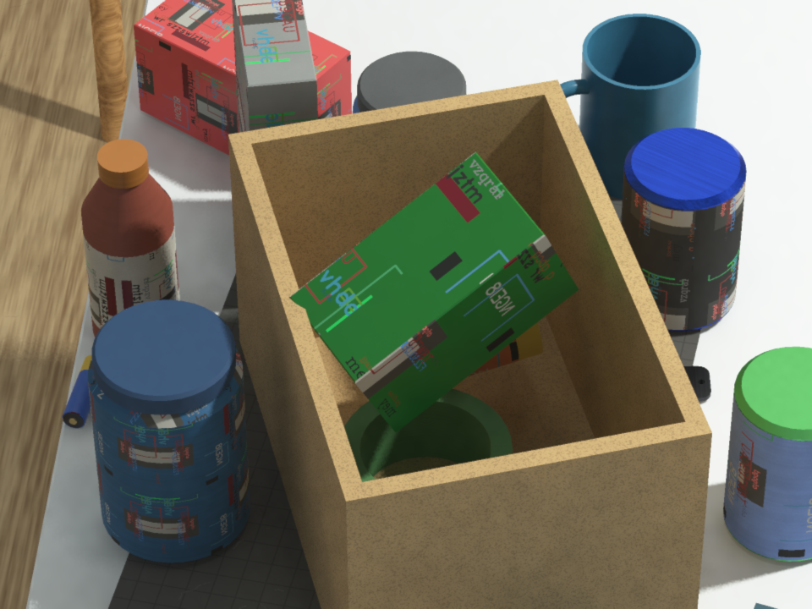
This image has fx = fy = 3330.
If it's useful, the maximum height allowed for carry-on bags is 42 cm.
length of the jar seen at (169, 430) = 15 cm
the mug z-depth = 209 cm
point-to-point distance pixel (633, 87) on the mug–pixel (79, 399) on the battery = 40 cm
